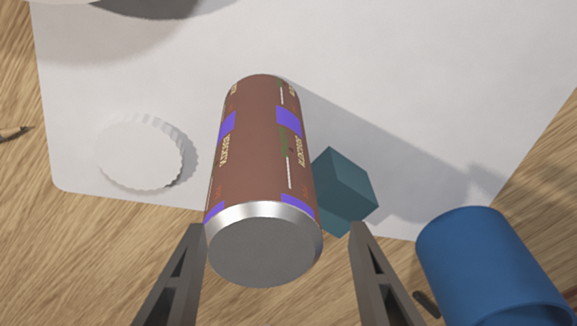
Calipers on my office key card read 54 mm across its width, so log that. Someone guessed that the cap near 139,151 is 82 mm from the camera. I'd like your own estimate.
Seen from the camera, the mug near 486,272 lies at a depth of 284 mm.
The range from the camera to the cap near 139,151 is 272 mm.
